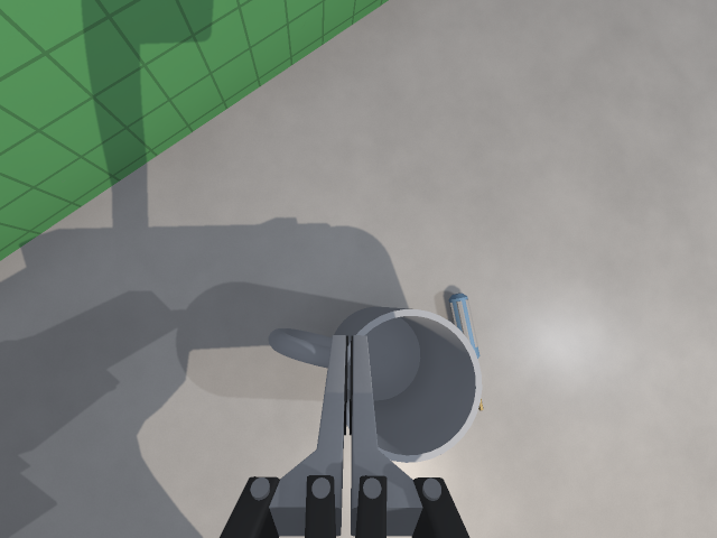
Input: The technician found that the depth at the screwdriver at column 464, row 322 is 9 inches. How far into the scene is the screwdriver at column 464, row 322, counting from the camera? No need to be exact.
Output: 9 inches, as you mentioned.
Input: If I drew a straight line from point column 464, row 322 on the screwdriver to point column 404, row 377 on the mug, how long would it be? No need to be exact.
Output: I get 2 inches.
